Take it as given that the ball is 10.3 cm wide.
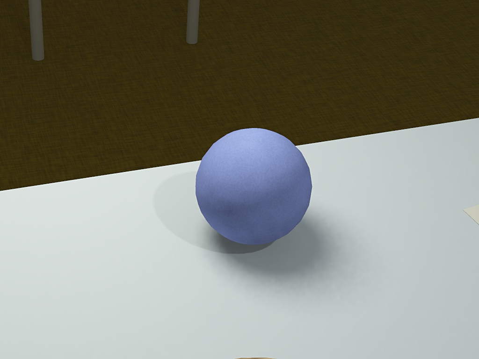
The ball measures 10.3 cm across.
